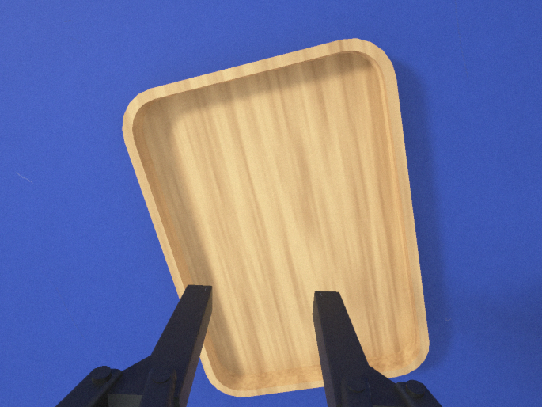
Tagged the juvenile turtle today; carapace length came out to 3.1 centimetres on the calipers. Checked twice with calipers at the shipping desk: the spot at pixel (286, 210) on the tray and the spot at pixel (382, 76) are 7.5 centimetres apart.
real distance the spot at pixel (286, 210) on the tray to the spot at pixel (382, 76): 7.5 centimetres
